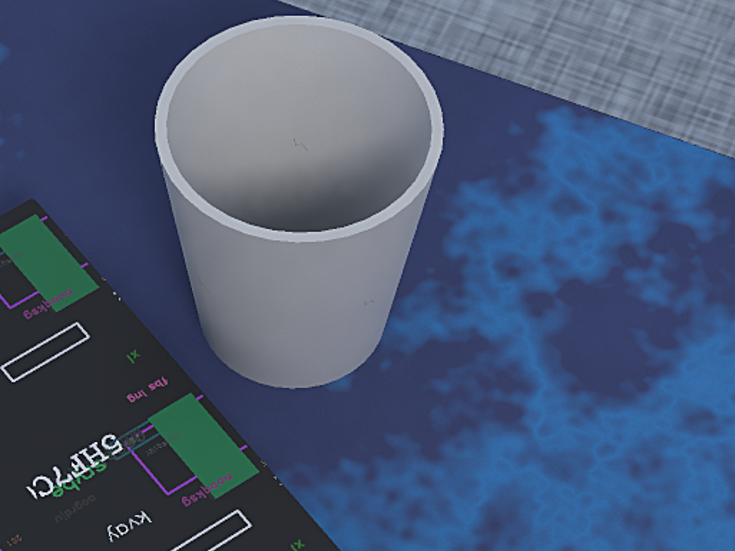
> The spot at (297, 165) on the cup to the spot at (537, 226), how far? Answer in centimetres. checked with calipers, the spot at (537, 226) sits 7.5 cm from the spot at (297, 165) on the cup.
7.5 cm.
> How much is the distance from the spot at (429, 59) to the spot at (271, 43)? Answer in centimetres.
10.6 cm.
